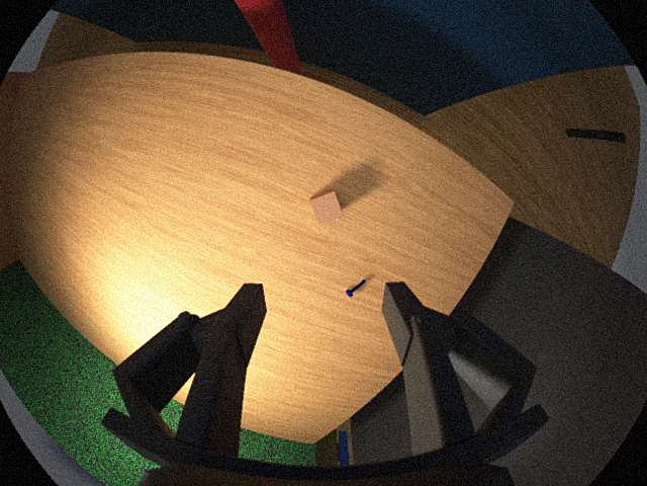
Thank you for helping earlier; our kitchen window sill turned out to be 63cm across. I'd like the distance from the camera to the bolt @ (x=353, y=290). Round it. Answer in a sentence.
The depth at the bolt @ (x=353, y=290) is 36cm.
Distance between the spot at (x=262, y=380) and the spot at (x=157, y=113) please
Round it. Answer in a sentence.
Measured in 3D, the distance from the spot at (x=262, y=380) to the spot at (x=157, y=113) is 61cm.
